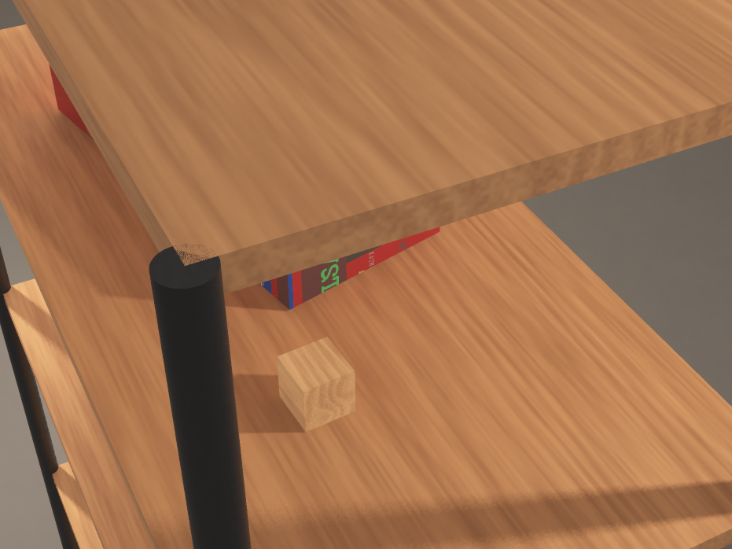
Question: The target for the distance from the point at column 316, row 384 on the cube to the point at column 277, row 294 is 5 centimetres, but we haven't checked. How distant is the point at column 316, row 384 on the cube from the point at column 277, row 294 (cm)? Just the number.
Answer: 7

